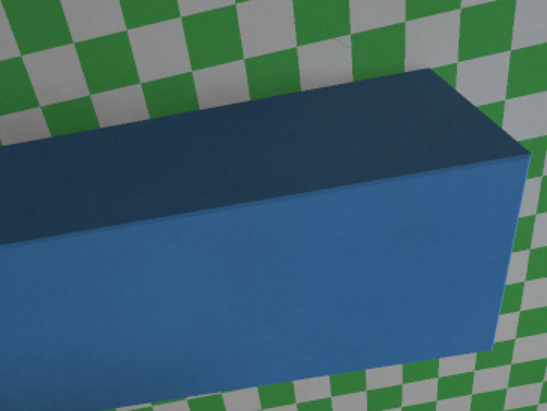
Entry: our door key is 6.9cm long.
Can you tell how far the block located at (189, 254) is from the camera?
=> ~10.6cm.
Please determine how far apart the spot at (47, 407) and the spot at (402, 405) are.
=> ~13.2cm.
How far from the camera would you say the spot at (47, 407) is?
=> ~12cm.
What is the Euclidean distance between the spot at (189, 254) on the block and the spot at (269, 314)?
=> ~2.2cm.
